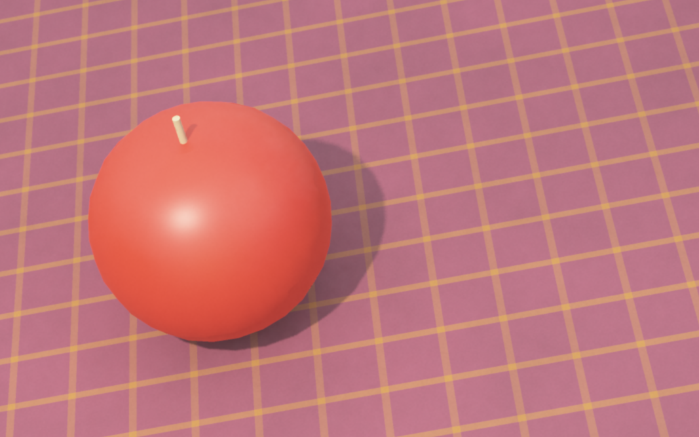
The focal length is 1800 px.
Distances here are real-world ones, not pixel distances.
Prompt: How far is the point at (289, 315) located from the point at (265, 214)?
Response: About 6.1 cm

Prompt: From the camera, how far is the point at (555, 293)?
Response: About 60.7 cm

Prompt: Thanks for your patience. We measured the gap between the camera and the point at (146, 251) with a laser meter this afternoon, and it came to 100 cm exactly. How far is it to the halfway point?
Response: 50 cm

